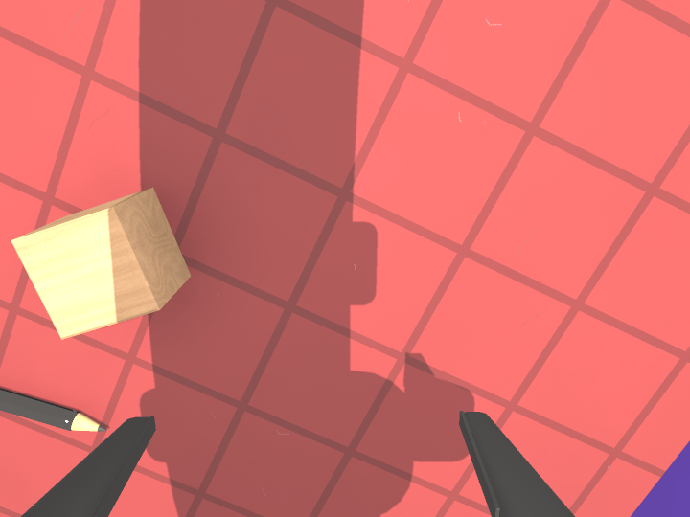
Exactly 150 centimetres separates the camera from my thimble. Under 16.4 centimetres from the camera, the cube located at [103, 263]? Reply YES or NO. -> NO
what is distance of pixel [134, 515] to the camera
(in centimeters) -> 28.3 centimetres
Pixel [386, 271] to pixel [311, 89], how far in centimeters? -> 8 centimetres
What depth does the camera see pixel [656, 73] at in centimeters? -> 21.2 centimetres
